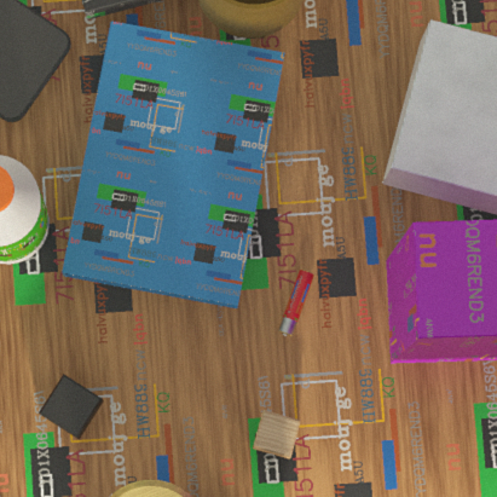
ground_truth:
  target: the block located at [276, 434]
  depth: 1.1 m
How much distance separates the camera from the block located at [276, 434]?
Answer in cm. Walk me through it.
Depth = 110.0 cm (from the question)
No estimate is needed, so the answer is 110.0 cm.
